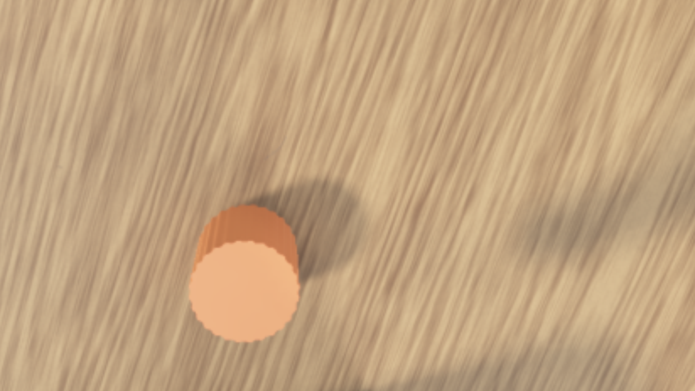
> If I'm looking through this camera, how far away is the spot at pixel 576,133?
Around 21.8 cm
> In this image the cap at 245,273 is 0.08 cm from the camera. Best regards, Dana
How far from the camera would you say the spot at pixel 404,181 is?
Around 21.8 cm
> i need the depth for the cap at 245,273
That 0.08 cm doesn't fit this picture. I'd estimate 19.7 cm.
